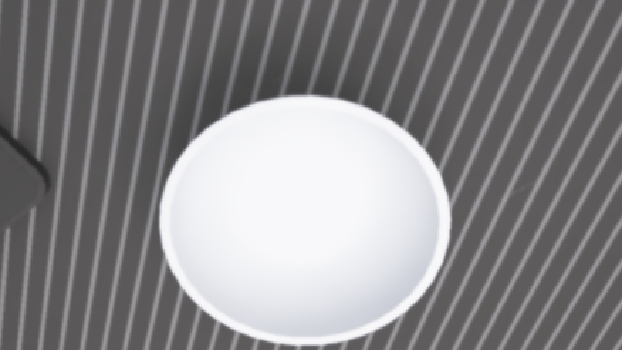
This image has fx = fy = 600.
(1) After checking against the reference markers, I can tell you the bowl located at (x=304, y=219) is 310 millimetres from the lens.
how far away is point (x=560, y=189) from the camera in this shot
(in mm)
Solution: 311
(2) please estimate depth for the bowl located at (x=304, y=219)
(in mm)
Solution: 310
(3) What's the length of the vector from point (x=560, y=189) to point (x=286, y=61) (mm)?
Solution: 153
